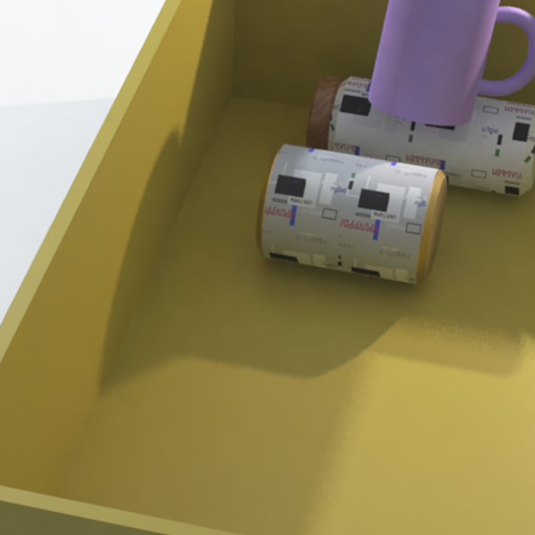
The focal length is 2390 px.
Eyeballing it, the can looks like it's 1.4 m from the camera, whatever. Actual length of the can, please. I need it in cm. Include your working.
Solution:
Depth ≈ 151.5 cm
Edges: (259, 198), (440, 228)
Span in the image = √((440 - 259)² + (228 - 198)²) = 183 px
True span = depth · span in the image / focal length = 151.5 · 183 / 2390 = 11.6 cm
